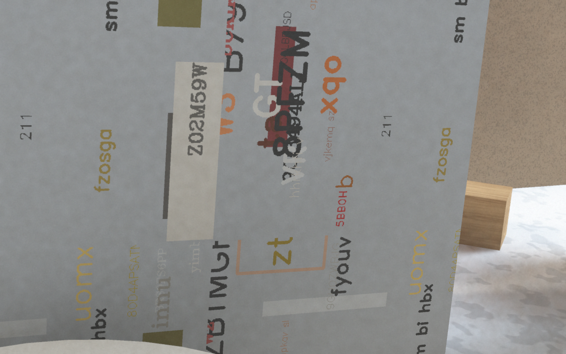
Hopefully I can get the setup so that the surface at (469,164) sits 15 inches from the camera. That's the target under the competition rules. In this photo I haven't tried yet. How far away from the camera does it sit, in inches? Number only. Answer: 18
